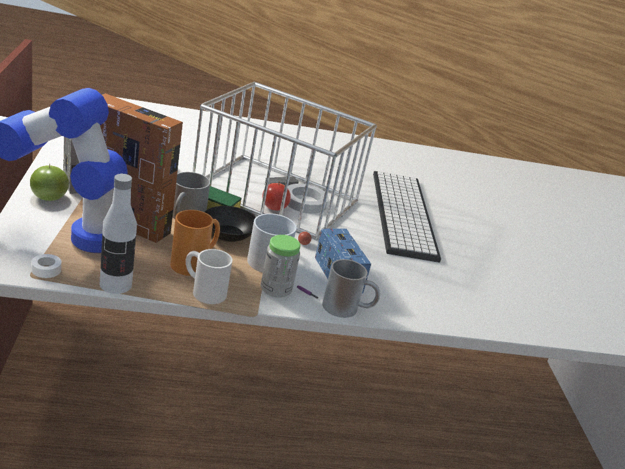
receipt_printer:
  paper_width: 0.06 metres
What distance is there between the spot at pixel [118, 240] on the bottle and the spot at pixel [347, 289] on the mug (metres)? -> roughly 0.4 metres
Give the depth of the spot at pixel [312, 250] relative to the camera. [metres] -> roughly 1.6 metres
